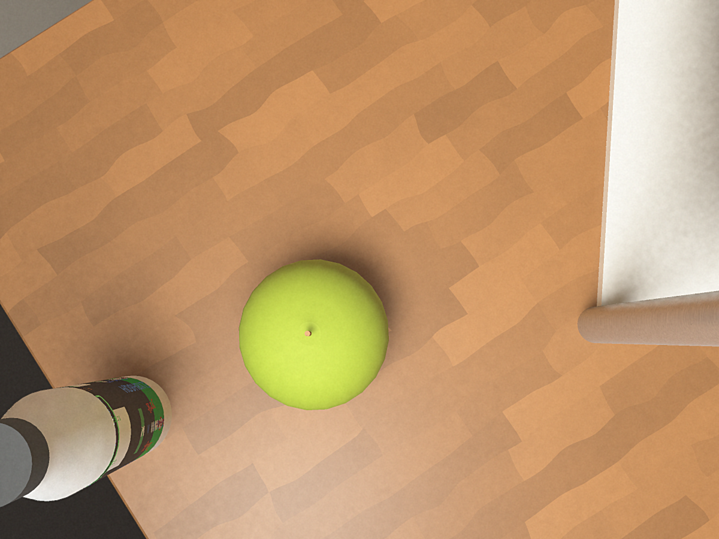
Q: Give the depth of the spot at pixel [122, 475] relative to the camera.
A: ~368 millimeters
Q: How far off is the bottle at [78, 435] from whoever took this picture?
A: ~260 millimeters
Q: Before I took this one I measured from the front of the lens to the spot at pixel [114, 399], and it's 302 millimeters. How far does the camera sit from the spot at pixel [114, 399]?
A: 302 millimeters
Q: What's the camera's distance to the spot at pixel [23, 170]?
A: ~386 millimeters
